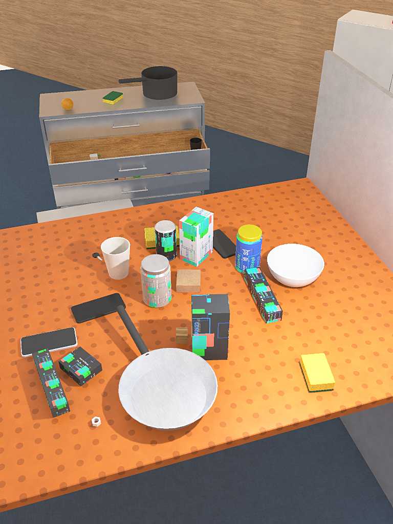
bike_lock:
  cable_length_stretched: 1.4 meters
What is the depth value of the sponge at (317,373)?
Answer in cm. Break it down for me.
Real size ≈ 9.9 cm
Edge pixels: (311, 354), (323, 391)
Size in the image = √((323 - 311)² + (391 - 354)²) = 39 px
Focal length ≈ 550 px
Distance from the camera = focal length × real size / size in the image = 550 × 9.9 / 39 = 139.6 cm
